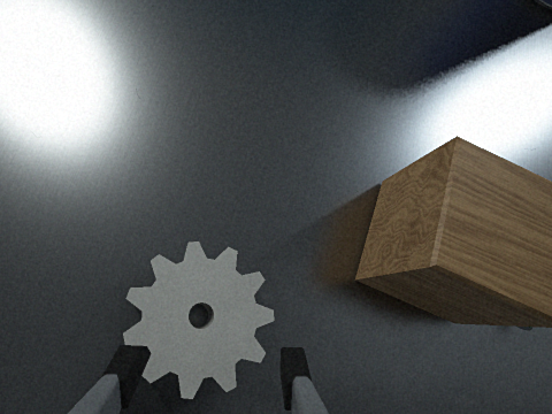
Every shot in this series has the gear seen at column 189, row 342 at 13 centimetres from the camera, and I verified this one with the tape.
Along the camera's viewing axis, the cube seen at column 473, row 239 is 13.5 centimetres out.
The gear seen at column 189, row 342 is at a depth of 13 centimetres.
